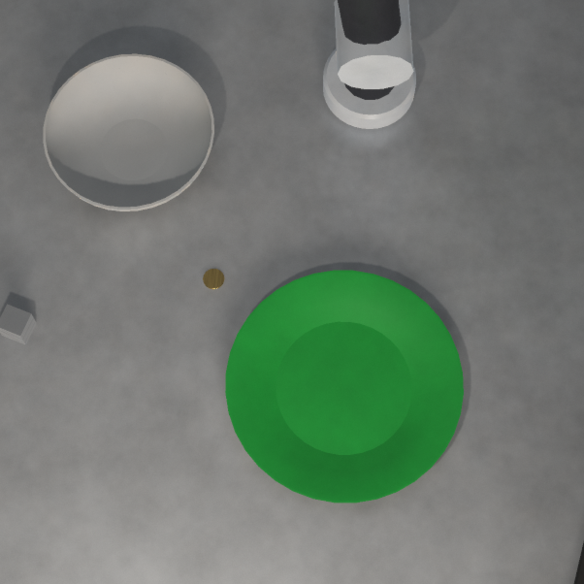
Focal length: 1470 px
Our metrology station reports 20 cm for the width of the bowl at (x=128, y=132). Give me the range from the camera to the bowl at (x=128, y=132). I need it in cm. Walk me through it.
Physical size: about 20.0 cm (from the question)
Opposite edges: (43, 132), (213, 132)
Size in pixels = 213 - 43 = 170 px
Depth = focal length * physical size / size in pixels = 1470 * 20.0 / 170 = 172.9 cm
